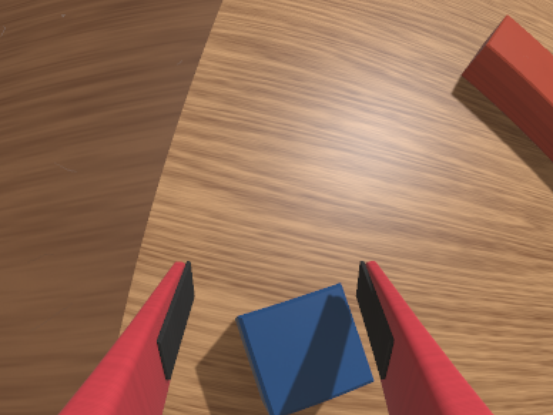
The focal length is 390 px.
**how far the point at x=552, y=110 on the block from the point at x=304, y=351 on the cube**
17.2cm

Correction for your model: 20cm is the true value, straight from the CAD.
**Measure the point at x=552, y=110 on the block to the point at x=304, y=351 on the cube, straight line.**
20cm

